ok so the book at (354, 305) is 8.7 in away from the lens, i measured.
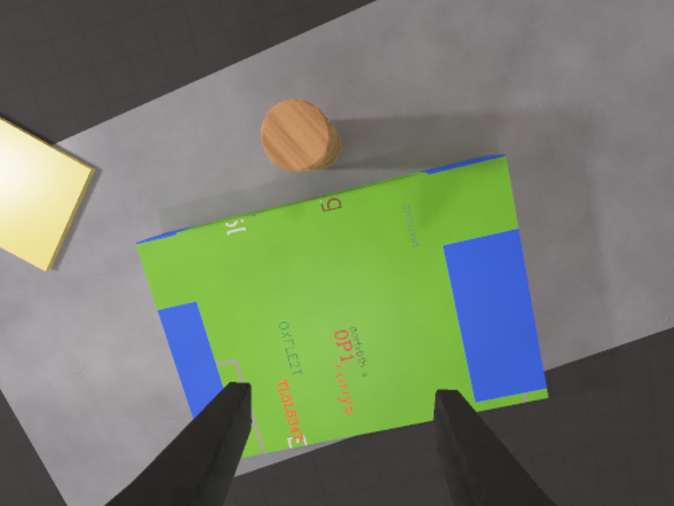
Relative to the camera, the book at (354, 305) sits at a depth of 8.7 in.
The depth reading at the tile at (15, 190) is 9.7 in.
